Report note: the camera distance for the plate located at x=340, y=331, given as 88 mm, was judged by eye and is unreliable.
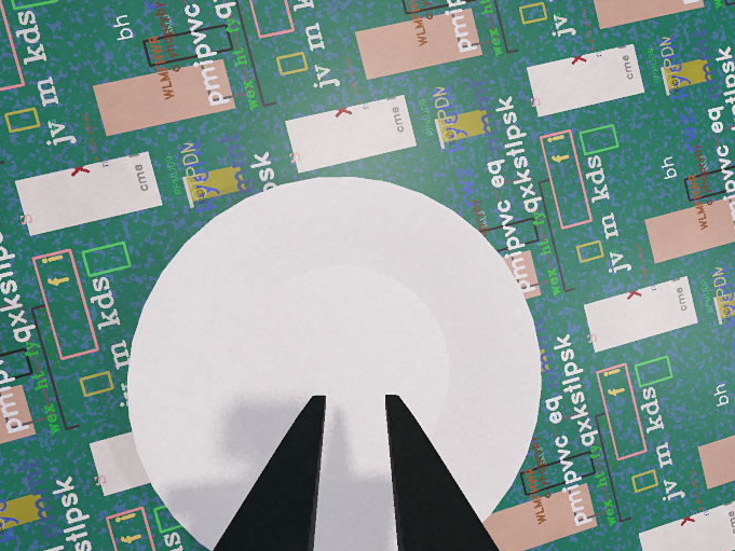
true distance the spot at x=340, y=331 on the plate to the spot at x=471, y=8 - 212 mm.
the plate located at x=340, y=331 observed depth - 247 mm.
